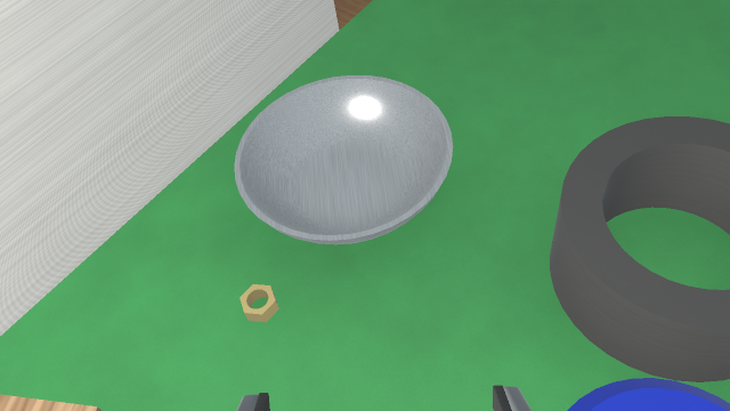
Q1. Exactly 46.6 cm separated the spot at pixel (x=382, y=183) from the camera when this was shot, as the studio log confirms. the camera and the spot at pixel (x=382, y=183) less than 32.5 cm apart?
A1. No.

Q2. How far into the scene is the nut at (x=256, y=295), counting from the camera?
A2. 42.2 cm.

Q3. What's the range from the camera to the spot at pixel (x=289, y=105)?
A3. 48.4 cm.

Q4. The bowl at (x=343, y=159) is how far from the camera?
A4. 48.4 cm.

